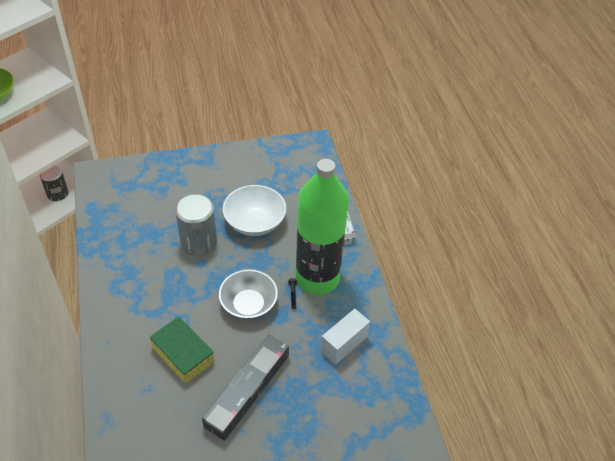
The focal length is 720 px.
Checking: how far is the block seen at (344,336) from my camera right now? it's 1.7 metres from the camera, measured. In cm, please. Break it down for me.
Depth ≈ 170.0 cm (as stated)
No estimate is needed, so the answer is 170.0 cm.
